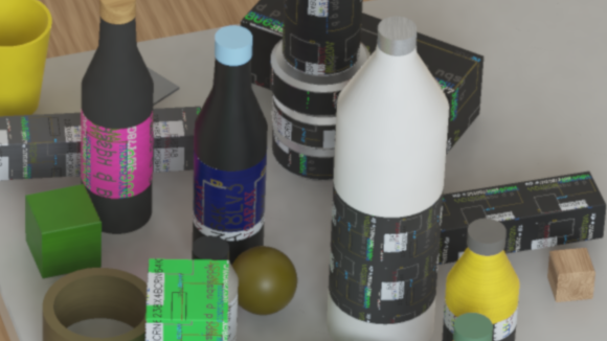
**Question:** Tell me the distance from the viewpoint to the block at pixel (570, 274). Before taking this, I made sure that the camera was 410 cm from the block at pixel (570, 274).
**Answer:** 410 cm

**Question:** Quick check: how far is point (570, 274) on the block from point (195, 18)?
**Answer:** 213 cm

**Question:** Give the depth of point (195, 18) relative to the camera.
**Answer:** 617 cm

